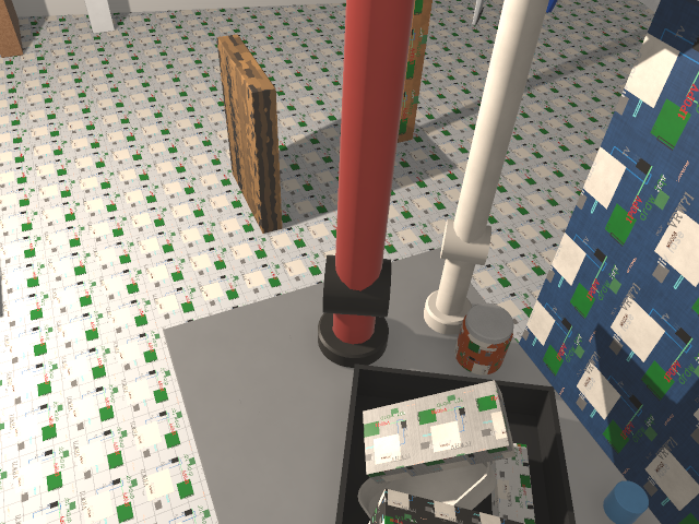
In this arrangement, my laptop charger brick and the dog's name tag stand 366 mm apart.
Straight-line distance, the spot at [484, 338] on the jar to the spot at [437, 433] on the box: 205 mm.
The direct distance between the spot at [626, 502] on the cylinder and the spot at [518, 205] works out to 1781 mm.
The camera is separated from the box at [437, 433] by 767 mm.
